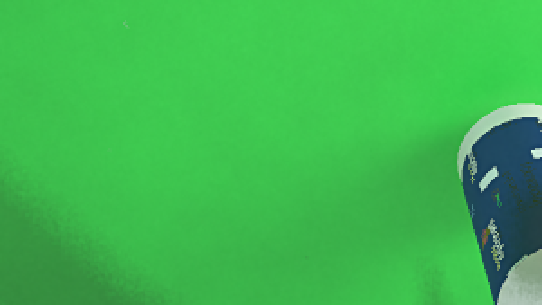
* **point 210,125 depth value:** 16.6 inches
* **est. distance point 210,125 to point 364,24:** 3.8 inches
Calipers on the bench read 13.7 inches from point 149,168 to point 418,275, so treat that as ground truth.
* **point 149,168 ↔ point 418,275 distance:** 13.7 inches
